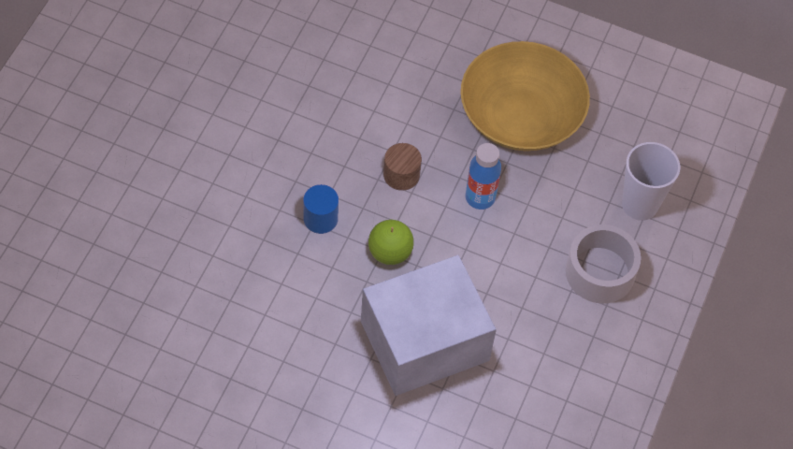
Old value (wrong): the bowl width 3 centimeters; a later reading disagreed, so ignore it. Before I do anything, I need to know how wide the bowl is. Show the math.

Depth ≈ 238.3 cm
Opposite edges: (461, 95), (589, 95)
Apparent size = 589 - 461 = 128 px
Focal length ≈ 1710 px
Physical size = depth * apparent size / focal length = 238.3 * 128 / 1710 = 17.8 cm
